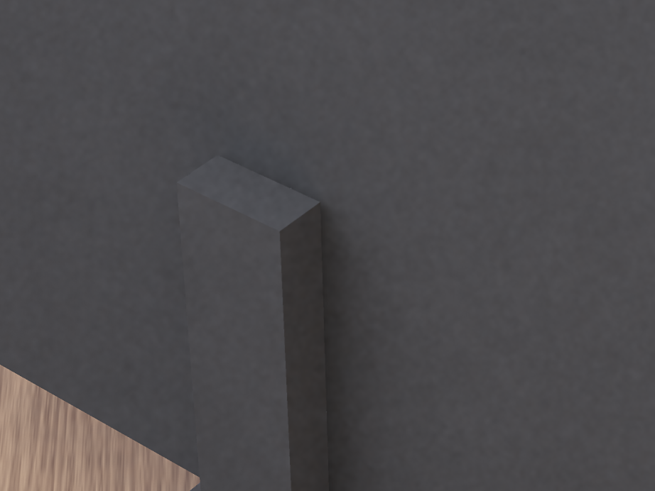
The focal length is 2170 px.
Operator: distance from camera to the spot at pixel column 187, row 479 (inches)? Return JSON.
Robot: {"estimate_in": 45.3}
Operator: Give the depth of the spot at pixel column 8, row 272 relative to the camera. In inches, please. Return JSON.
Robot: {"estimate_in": 41.4}
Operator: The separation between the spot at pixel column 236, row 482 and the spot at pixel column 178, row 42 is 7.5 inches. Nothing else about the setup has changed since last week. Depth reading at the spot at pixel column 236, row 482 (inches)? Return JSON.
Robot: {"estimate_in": 35.3}
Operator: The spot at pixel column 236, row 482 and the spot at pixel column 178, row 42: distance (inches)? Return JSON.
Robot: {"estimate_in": 7.5}
